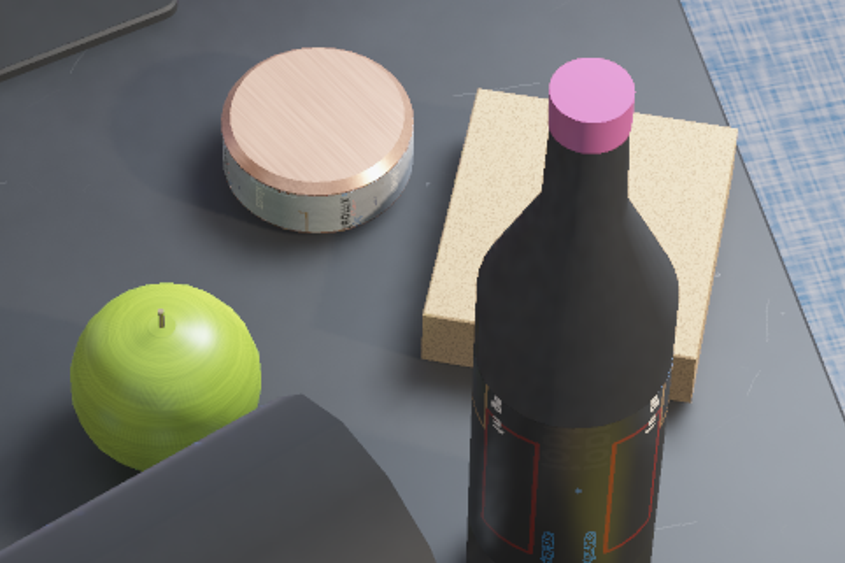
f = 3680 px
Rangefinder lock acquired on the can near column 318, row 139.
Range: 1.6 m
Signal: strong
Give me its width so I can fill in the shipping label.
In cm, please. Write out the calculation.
Depth = 160.0 cm (as stated)
Edges: (223, 140), (412, 140)
Size in pixels = 412 - 223 = 189 px
True size = depth * size in pixels / focal length = 160.0 * 189 / 3680 = 8.2 cm
